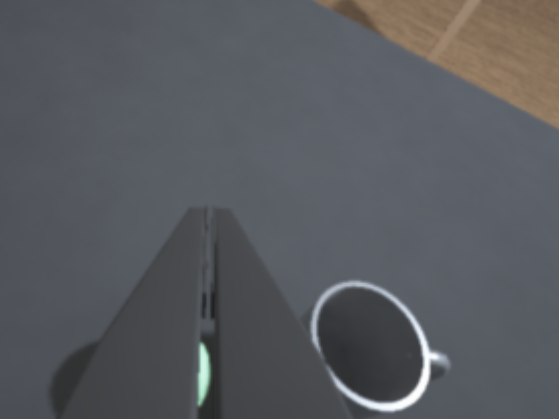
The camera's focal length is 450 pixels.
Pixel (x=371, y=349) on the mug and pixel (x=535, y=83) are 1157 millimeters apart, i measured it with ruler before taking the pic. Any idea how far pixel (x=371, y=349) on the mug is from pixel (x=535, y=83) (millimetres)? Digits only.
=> 1157
